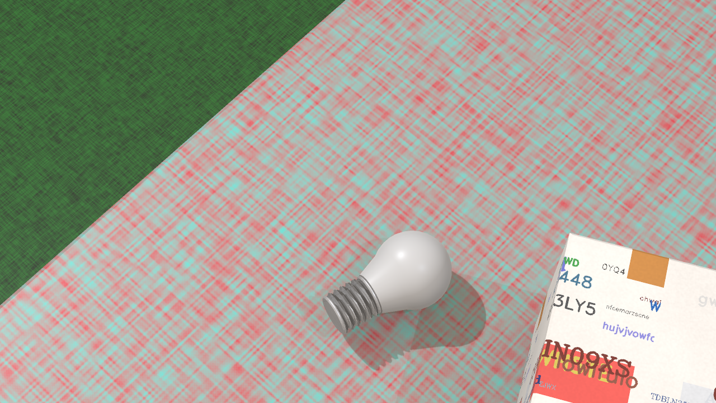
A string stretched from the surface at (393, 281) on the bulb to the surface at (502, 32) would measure 11.7cm.
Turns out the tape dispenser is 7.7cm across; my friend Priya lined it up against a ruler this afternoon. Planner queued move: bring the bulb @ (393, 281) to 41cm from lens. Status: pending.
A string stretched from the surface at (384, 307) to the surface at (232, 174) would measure 7.6cm.
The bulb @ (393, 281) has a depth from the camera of 40.8cm.
